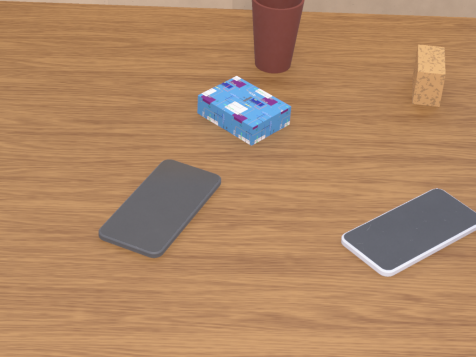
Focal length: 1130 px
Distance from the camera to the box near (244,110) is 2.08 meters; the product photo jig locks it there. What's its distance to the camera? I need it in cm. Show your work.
Distance = 208.0 cm (your figure)
There's nothing to calculate: the depth is 208.0 cm.
